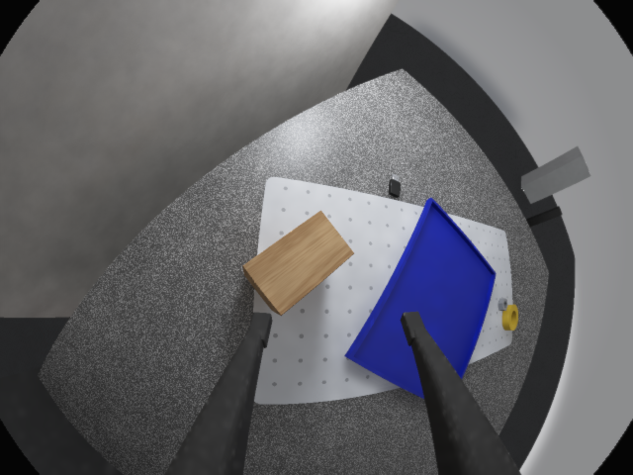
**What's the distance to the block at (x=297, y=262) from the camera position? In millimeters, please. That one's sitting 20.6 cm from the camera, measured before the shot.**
206

